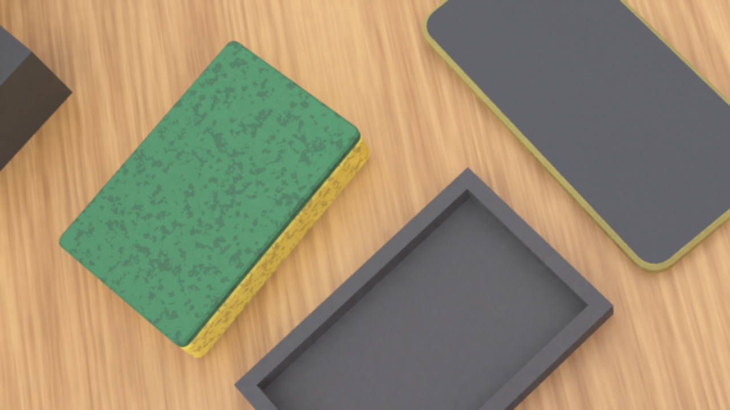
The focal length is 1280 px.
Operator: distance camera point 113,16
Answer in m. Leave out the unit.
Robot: 0.585
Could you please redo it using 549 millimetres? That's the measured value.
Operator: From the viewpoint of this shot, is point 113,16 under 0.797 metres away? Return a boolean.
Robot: True
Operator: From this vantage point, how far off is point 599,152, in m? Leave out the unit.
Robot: 0.479
